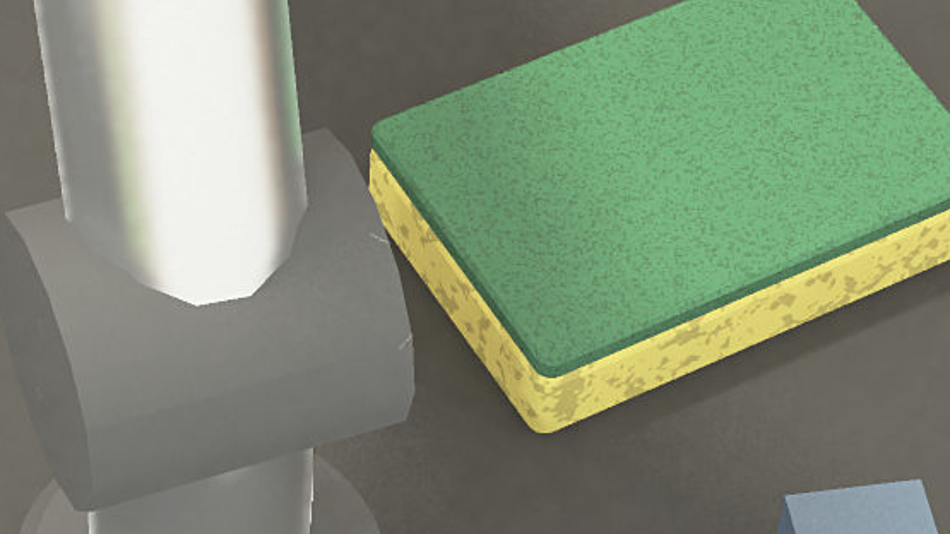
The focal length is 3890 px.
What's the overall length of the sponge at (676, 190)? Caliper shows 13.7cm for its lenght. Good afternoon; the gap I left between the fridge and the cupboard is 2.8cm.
You said it's 13.7cm.

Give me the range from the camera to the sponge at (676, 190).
The camera is 95.9cm from the sponge at (676, 190).

